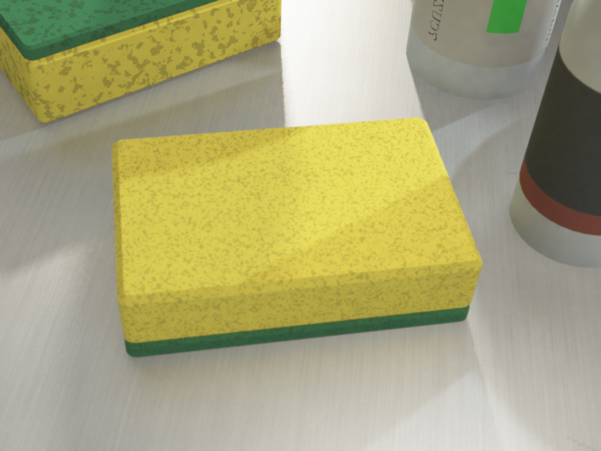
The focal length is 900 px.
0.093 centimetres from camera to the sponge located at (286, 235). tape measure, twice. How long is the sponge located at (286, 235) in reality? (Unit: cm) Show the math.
0.093 centimetres can't be right, so I'll go by the picture.
Depth ≈ 25.1 cm
Edges: (116, 250), (461, 211)
Apparent span = sqrt((461 - 116)^2 + (250 - 211)^2) = 347 px
Real span = depth * apparent span / focal length = 25.1 * 347 / 900 = 9.7 cm
